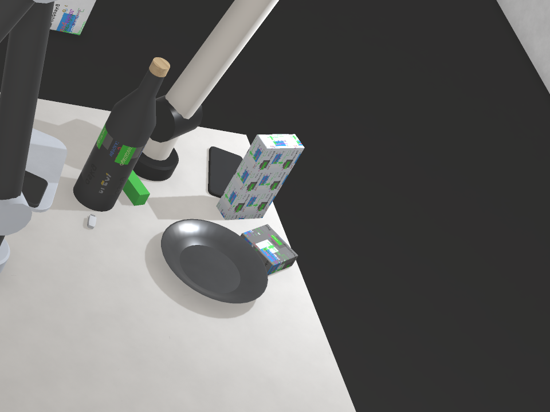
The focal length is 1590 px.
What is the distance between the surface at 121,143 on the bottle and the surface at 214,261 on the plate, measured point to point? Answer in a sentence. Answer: The distance is about 28cm.
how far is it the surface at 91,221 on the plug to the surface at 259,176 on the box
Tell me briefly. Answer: About 32cm.
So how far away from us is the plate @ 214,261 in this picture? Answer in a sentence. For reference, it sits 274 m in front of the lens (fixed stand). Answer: It looks closer to 274cm, so I'd double-check that 274 m.
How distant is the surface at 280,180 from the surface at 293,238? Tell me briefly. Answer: 160cm
